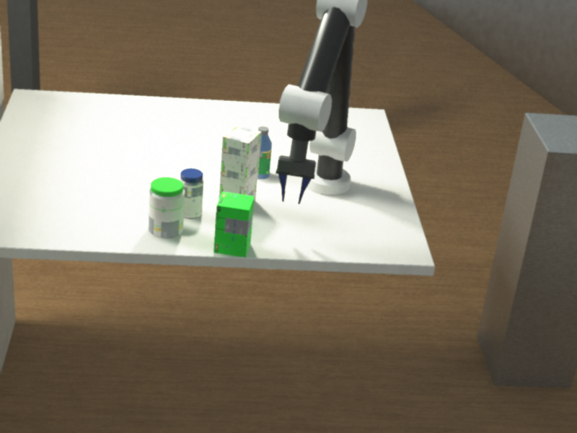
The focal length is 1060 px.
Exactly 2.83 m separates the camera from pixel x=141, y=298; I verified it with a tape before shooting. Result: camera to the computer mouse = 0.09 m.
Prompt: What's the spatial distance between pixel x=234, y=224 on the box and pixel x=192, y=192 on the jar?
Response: It comes to 0.14 m.

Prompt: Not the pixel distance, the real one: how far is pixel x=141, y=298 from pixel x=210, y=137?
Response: 0.74 m

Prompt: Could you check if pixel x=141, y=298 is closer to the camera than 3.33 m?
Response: Yep

